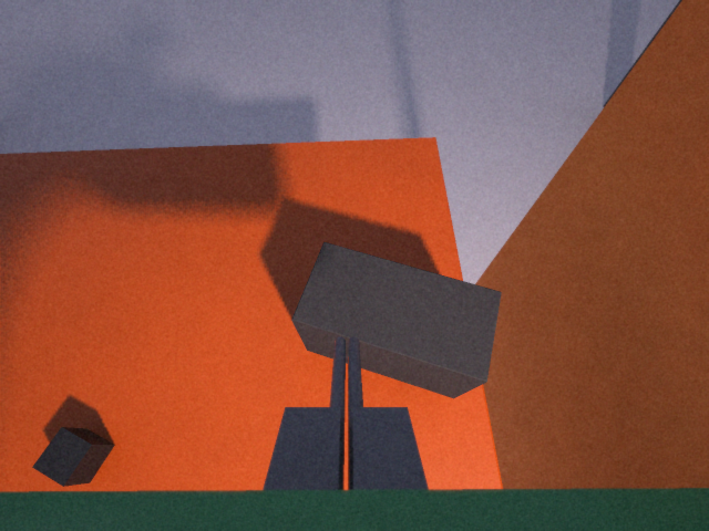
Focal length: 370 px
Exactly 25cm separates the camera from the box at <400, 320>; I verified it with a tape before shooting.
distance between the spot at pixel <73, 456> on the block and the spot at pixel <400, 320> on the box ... 25.7cm.
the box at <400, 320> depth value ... 25cm.
